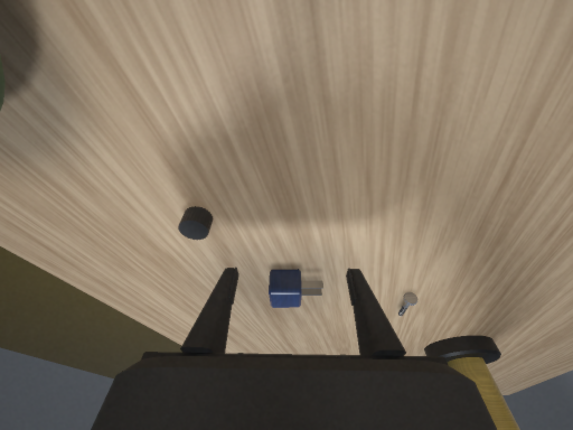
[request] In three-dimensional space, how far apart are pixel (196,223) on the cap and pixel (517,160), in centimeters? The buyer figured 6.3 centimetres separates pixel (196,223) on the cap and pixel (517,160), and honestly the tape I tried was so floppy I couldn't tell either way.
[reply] 17.9 centimetres
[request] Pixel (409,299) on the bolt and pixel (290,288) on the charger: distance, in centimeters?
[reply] 12.1 centimetres
